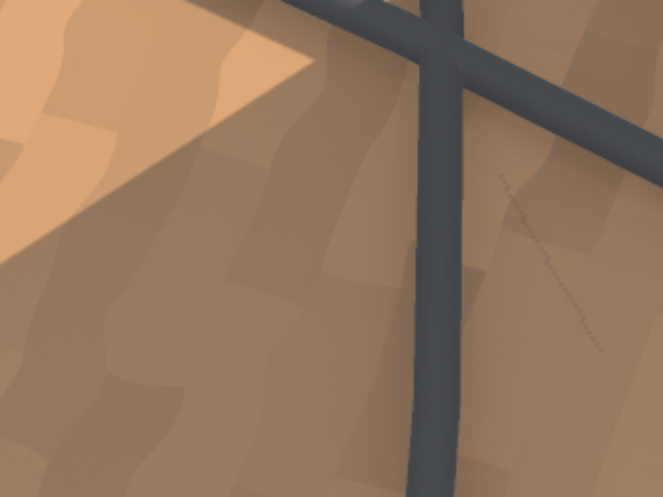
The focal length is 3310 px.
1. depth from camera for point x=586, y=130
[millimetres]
369 millimeters
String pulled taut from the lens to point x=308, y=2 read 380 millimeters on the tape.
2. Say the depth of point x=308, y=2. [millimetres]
380 millimeters
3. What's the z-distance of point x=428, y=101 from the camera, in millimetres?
370 millimeters
